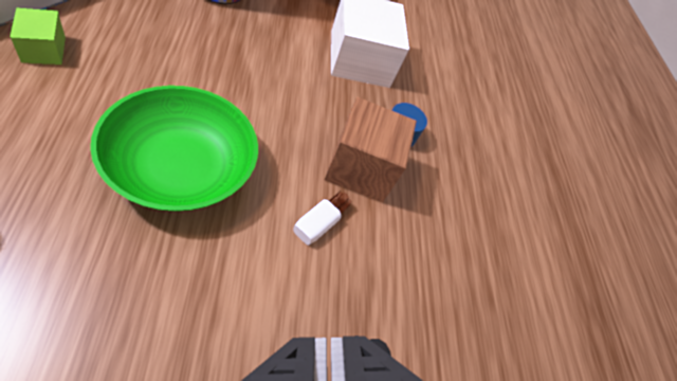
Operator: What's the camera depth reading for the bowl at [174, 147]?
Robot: approx. 296 millimetres
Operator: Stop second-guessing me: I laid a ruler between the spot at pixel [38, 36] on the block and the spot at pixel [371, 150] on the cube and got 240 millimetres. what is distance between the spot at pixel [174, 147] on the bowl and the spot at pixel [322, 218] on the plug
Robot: approx. 113 millimetres
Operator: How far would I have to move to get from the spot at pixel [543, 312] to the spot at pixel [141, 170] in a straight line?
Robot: approx. 294 millimetres
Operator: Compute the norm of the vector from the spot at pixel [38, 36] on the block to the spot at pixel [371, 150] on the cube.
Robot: 240 millimetres
